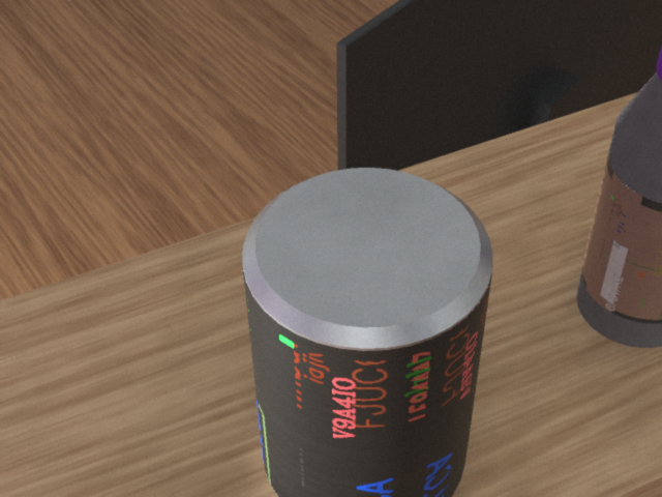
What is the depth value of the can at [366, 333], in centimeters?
28.2
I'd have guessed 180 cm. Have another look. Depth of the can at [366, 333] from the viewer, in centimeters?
28.2
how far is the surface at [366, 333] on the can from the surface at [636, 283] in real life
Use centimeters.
15.3
